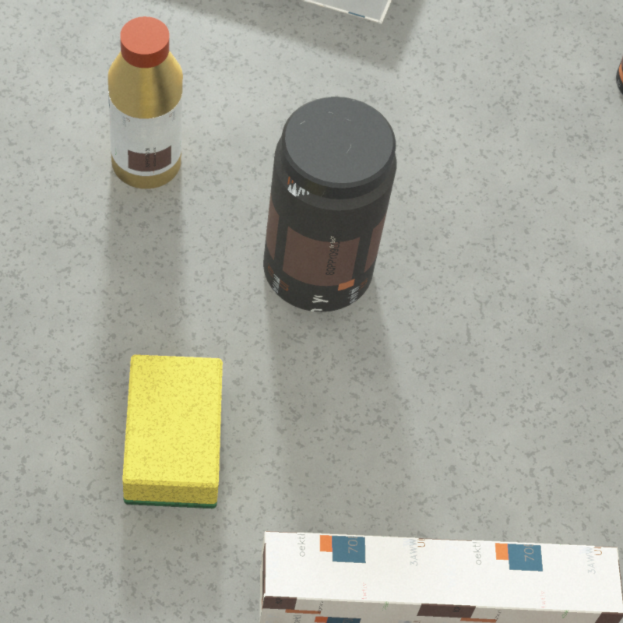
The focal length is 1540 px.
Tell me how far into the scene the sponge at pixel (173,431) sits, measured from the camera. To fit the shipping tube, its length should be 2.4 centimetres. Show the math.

Physical span ≈ 9.0 cm
Endpoints: (169, 506), (176, 357)
Apparent span = √((176 − 169)² + (506 − 357)²) = 149 px
Depth = focal length × physical span / apparent span = 1540 × 9.0 / 149 = 93.0 cm
